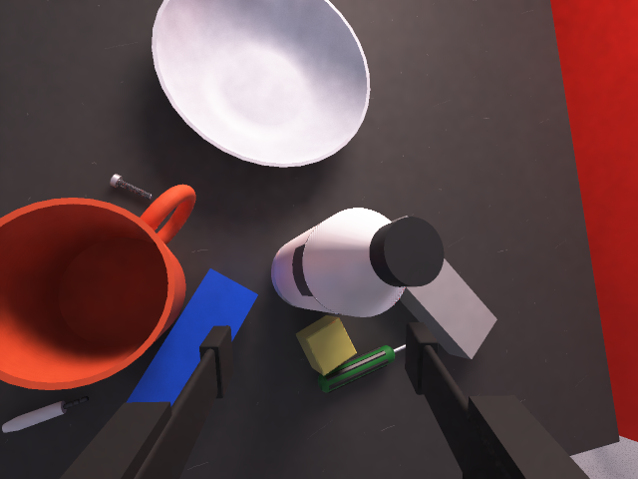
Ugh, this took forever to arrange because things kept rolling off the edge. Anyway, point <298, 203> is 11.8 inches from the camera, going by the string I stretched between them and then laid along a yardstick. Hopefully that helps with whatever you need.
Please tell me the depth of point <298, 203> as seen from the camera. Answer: 11.8 inches
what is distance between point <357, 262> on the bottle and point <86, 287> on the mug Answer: 7.9 inches
